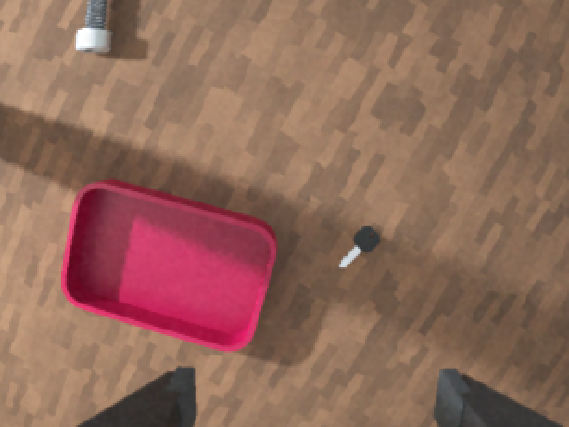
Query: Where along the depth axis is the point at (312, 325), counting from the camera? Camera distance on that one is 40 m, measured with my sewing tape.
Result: About 0.467 m, going by the photo. Is 40 m a typo?
